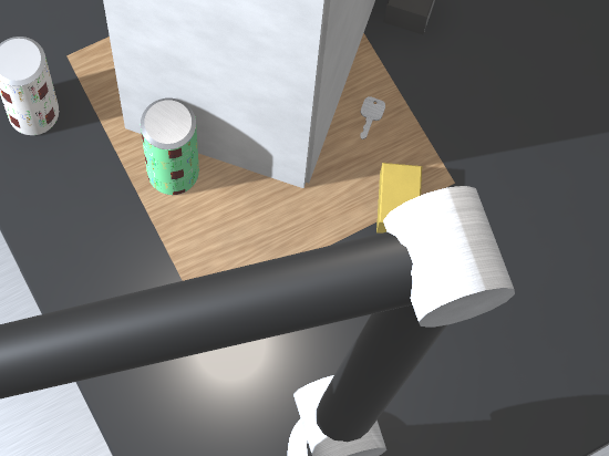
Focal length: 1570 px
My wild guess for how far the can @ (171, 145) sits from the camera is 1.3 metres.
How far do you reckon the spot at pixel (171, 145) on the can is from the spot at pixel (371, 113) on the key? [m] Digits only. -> 0.26
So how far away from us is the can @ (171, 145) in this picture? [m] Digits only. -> 1.48
